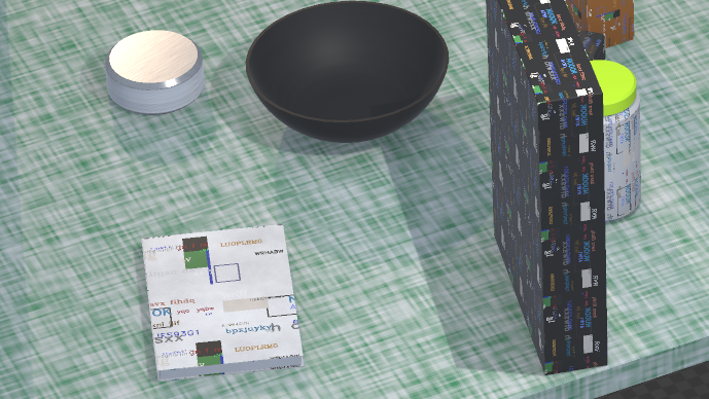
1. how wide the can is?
0.3 ft
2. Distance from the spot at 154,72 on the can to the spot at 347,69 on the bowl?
0.6 ft
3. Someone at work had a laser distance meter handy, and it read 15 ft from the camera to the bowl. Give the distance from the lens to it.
15 ft
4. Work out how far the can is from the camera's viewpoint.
14.9 ft
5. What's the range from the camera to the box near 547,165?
13.5 ft
